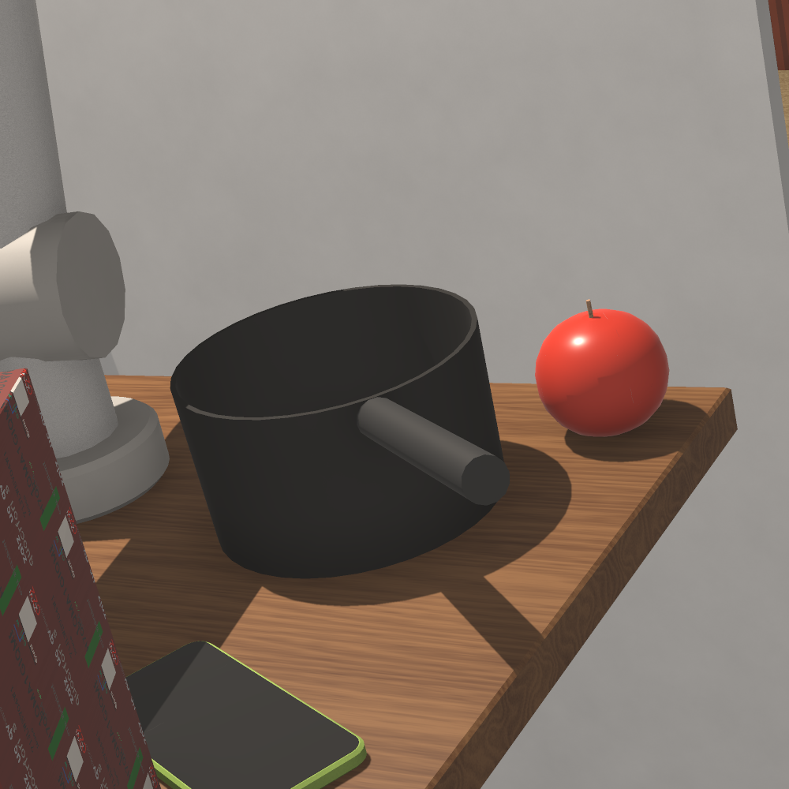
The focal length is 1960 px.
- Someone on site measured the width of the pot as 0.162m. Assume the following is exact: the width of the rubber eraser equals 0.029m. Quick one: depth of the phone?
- 0.892m
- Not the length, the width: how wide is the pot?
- 0.162m
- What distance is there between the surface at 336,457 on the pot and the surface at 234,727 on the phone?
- 0.16m
